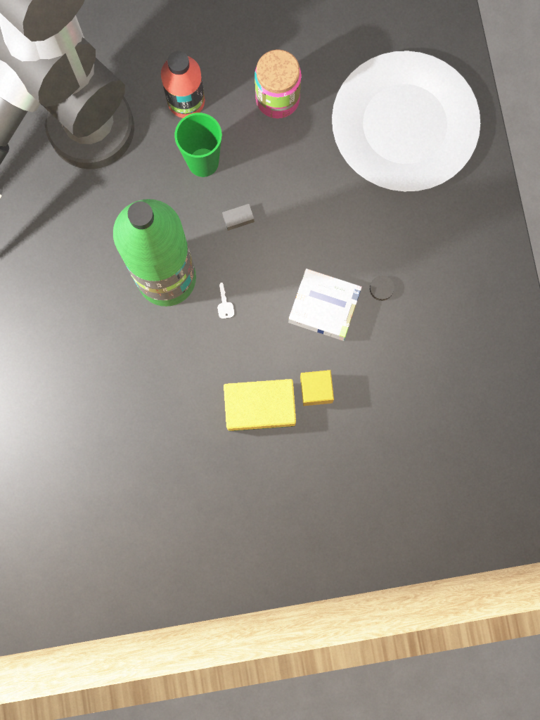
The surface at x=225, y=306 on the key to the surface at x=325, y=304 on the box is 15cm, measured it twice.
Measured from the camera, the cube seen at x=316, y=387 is 150cm away.
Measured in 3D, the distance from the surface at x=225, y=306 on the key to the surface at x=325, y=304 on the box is 15cm.
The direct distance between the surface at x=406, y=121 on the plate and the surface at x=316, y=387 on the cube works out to 44cm.
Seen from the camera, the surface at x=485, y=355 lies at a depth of 156cm.
